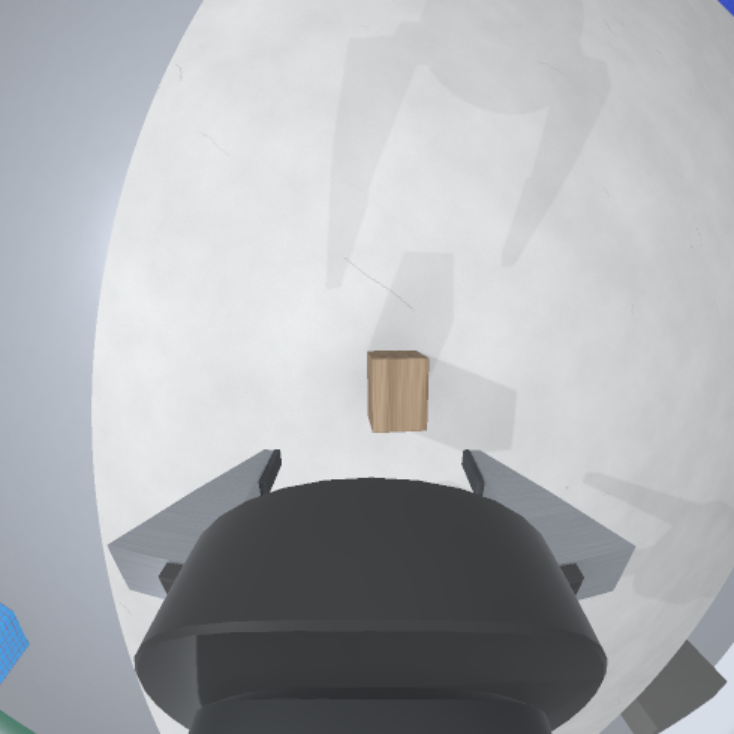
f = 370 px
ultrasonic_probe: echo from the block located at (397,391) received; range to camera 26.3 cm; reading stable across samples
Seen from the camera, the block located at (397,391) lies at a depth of 26.3 cm.
